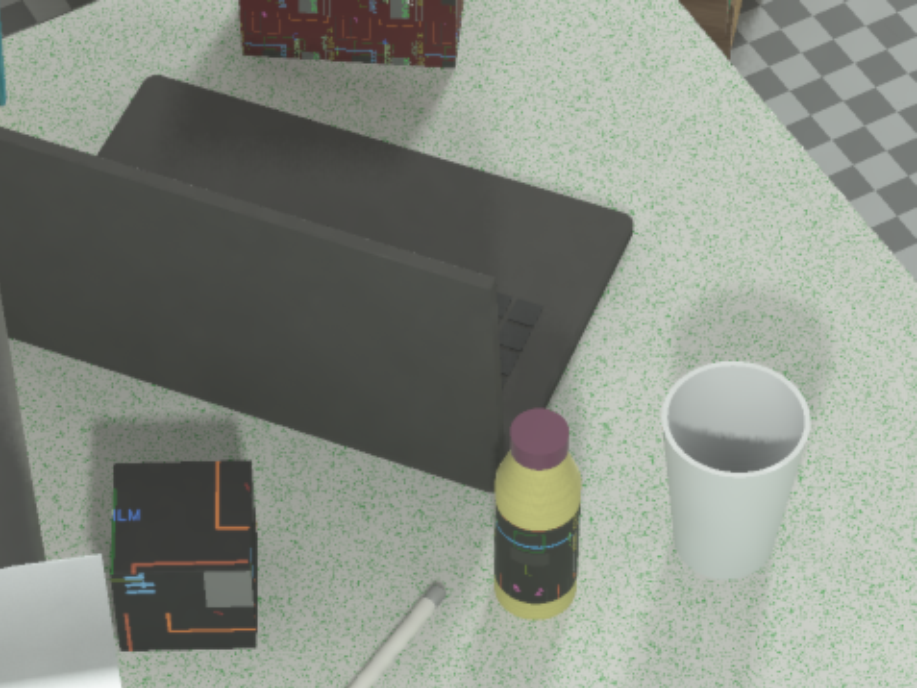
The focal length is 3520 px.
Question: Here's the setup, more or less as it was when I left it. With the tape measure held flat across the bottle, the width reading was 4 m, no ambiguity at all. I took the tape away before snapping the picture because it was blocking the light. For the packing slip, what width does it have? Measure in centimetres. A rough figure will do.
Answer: About 4 cm, going by the photo. Is 4 m a typo?

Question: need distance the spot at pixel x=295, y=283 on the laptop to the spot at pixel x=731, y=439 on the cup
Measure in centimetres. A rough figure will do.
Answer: 25 cm.

